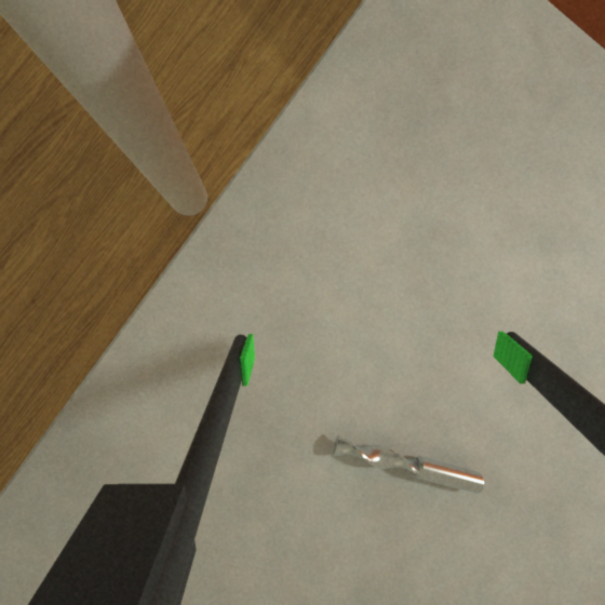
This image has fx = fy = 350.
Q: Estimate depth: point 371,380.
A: about 20.9 cm
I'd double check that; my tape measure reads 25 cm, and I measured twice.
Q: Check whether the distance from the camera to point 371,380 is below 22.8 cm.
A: nope
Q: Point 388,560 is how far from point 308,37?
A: about 127 cm
